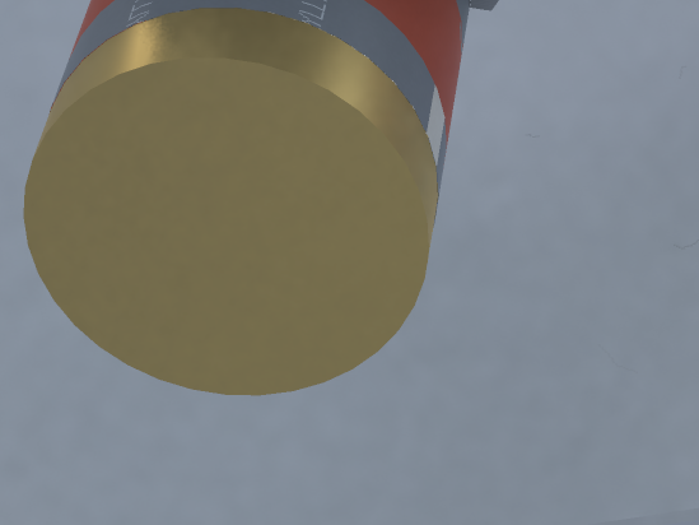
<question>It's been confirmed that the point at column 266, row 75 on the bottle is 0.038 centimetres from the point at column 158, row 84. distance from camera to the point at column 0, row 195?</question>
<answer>Looks like 82.1 centimetres.</answer>
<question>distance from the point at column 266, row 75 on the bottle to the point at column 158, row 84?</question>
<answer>0.038 centimetres can't be right. It looks like about 1.7 centimetres.</answer>
